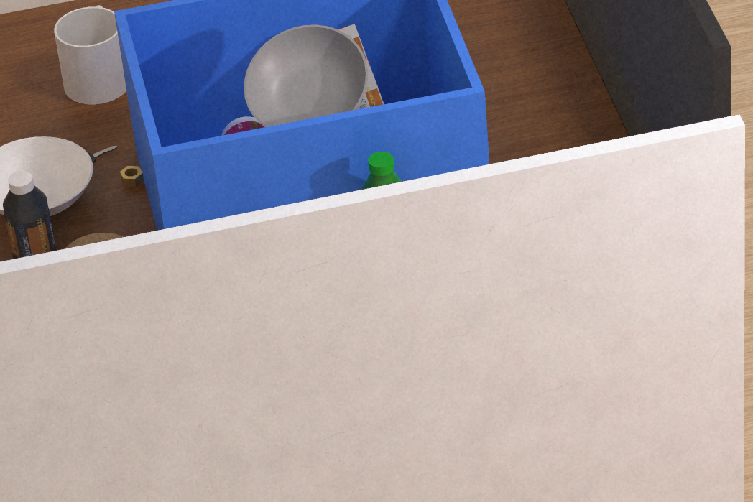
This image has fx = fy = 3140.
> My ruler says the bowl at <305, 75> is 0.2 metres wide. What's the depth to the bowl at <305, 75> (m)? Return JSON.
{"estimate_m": 5.12}
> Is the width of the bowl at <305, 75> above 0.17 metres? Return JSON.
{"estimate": true}
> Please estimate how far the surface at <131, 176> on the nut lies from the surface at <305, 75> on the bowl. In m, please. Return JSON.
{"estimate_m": 0.41}
